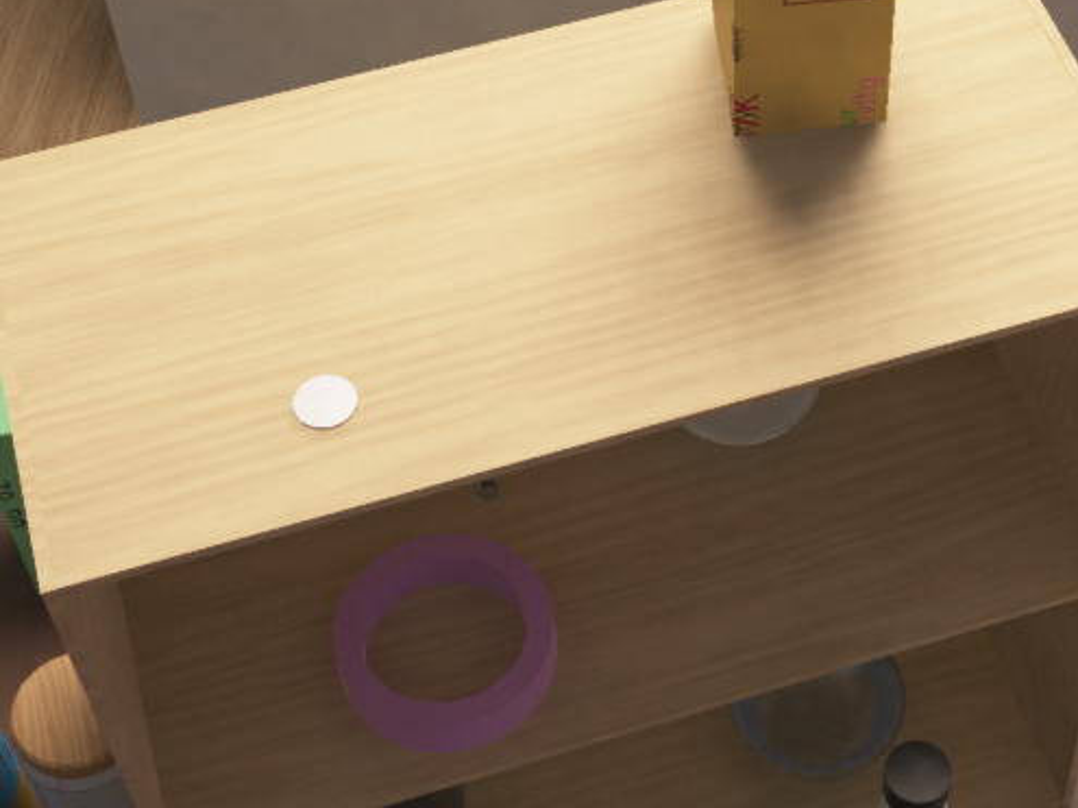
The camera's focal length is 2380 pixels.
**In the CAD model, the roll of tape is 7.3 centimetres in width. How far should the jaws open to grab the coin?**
1.7 centimetres wide.

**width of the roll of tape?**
It's 7.3 centimetres, as stated.

